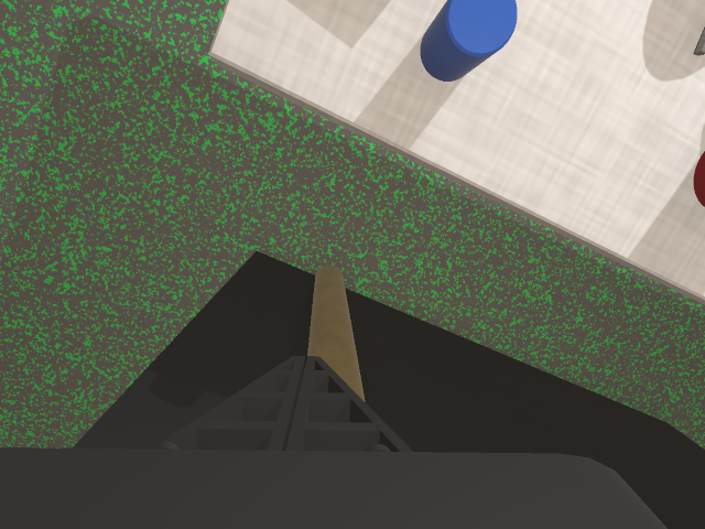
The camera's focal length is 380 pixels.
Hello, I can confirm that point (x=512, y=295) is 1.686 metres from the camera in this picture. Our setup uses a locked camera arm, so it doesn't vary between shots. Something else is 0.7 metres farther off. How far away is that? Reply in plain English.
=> That would be 2.386 metres.
